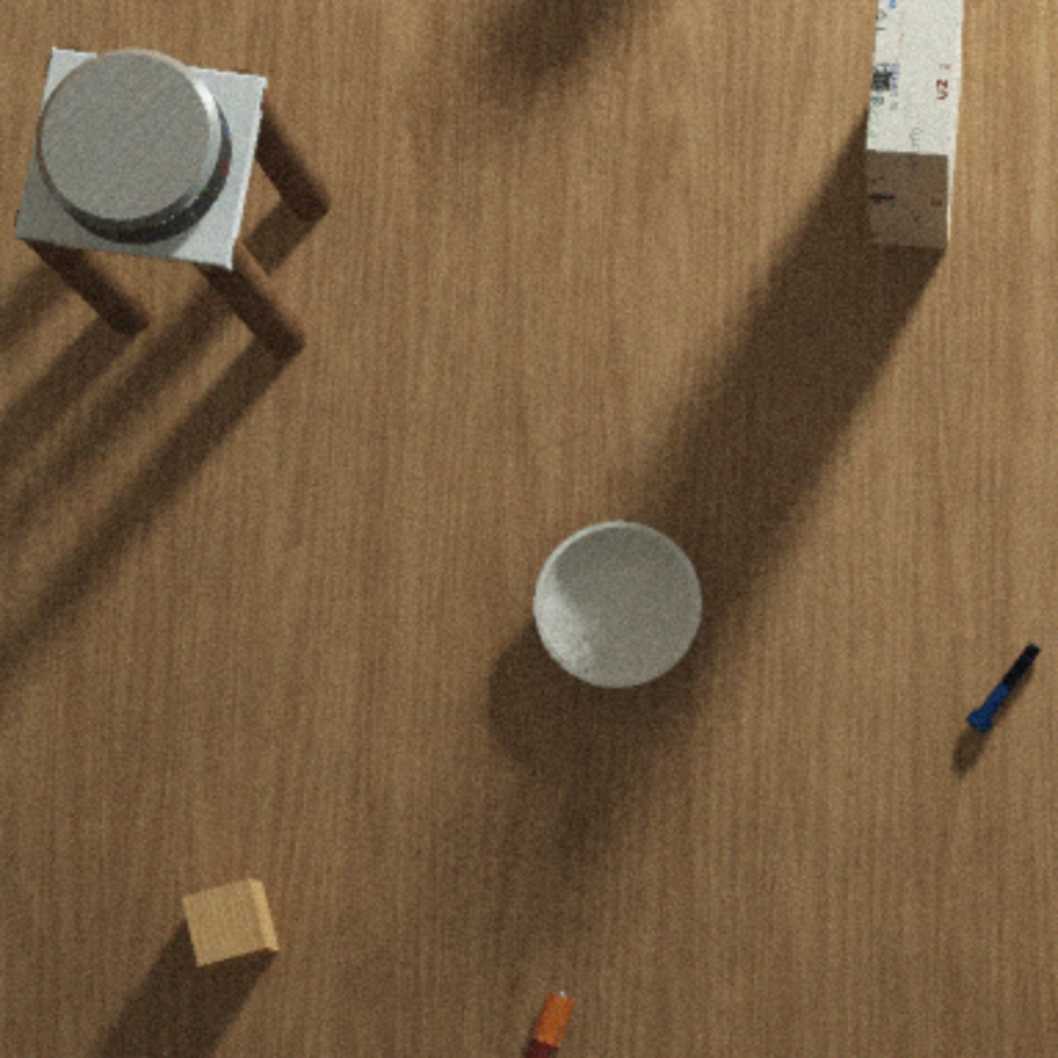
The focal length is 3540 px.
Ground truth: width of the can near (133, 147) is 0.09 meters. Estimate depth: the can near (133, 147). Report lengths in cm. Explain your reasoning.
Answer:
True size = 9.0 cm (given)
Edge pixels: (66, 77), (203, 214)
Size in pixels = sqrt((203 - 66)**2 + (214 - 77)**2) = 194 px
Depth = focal length * true size / size in pixels = 3540 * 9.0 / 194 = 164.2 cm
